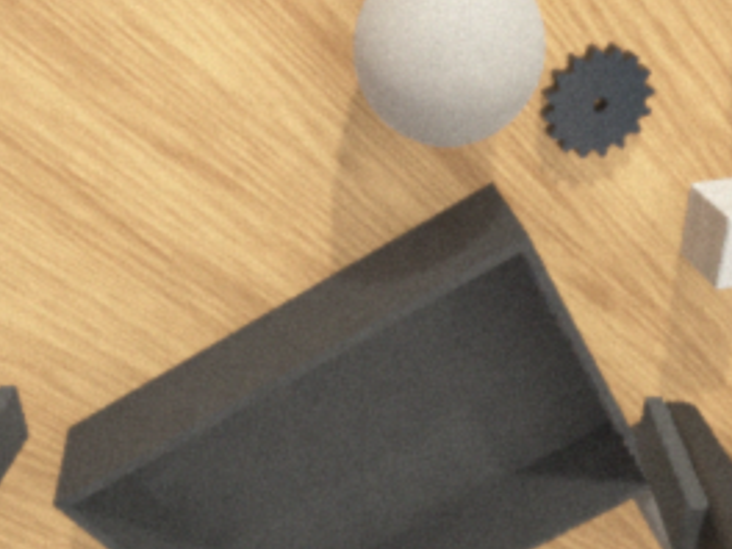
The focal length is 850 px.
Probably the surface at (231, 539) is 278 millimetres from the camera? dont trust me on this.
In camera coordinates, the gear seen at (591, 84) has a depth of 381 millimetres.
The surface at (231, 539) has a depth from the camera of 499 millimetres.
